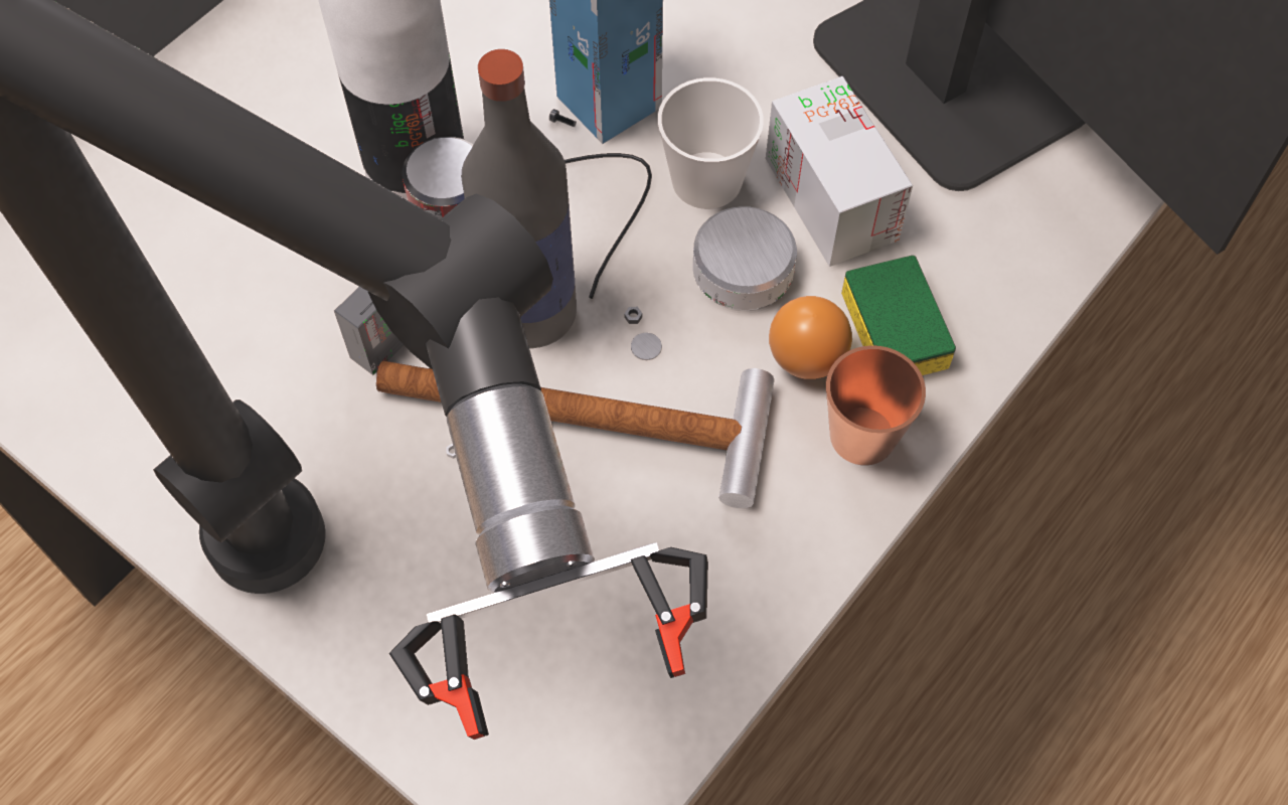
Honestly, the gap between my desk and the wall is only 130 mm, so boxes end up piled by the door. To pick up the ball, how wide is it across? I'd put it at 59 mm.
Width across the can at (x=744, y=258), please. Roughly 83 mm.
